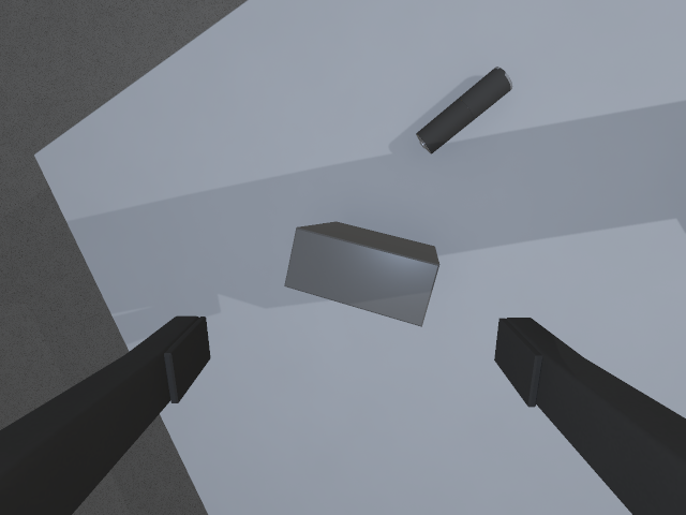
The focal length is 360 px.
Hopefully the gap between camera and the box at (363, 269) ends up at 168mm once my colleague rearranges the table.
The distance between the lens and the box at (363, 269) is 189mm.
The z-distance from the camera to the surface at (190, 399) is 339mm.
